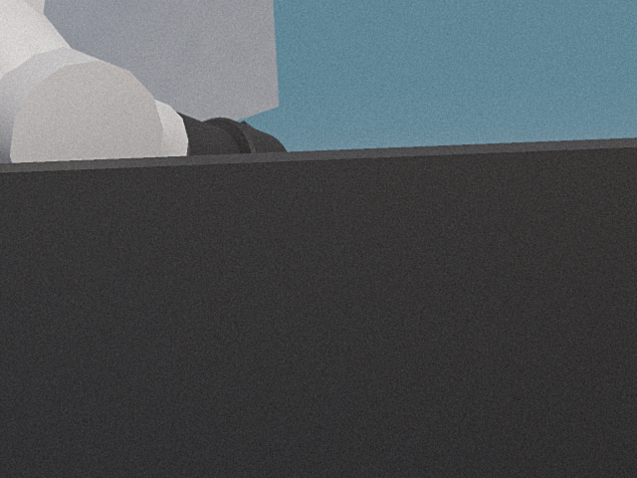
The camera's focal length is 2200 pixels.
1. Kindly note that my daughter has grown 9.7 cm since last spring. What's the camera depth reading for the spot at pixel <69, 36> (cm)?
~640 cm
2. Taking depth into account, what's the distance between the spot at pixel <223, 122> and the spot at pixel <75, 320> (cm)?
~21.1 cm
